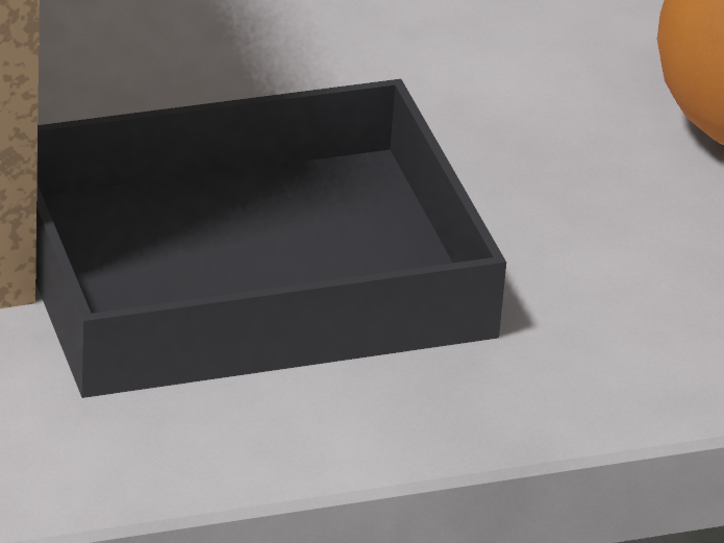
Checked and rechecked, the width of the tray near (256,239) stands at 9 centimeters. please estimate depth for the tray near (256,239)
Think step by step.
Real size = 9.0 cm (from the question)
Edge pixels: (35, 265), (472, 202)
Size in pixels = √((472 − 35)² + (265 − 202)²) = 442 px
Focal length ≈ 3770 px
Depth = focal length × real size / size in pixels = 3770 × 9.0 / 442 = 76.8 cm
